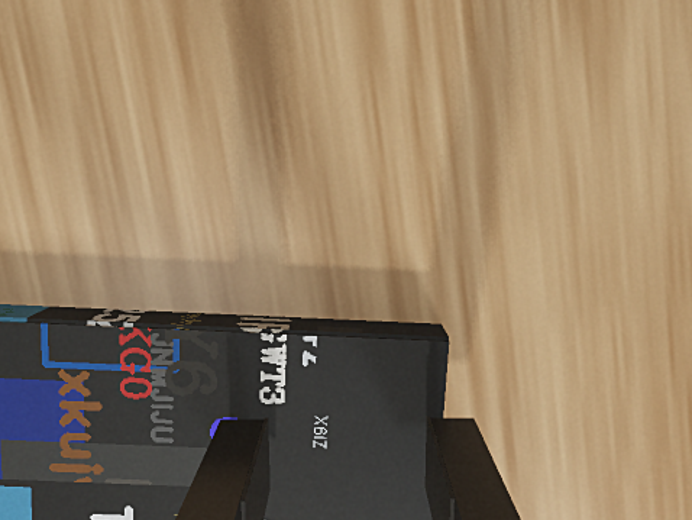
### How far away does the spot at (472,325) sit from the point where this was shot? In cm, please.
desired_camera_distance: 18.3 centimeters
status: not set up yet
17.3 centimetres

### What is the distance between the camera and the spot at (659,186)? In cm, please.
16.7 centimetres

